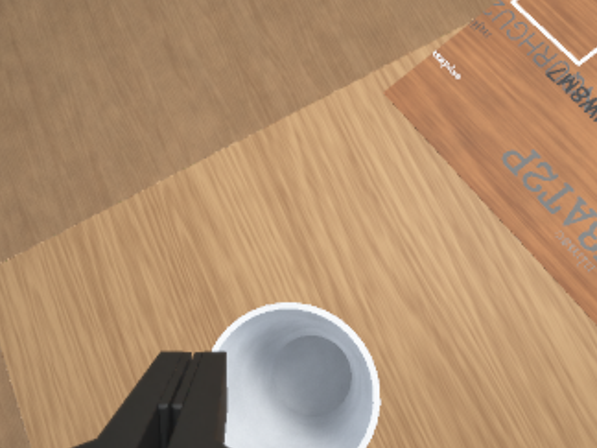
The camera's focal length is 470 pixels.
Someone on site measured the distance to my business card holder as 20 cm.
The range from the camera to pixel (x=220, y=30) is 121.8 cm.
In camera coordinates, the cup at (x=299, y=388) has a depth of 32.3 cm.
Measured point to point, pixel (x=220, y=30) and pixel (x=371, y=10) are 36.7 cm apart.
